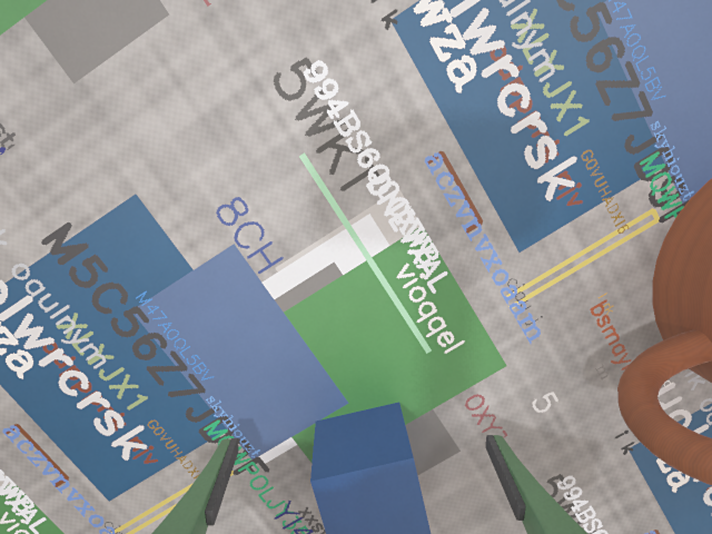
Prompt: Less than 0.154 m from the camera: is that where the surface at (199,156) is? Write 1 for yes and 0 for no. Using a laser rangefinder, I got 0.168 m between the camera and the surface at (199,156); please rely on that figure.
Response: 0

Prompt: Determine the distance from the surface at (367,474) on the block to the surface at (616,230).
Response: 0.137 m

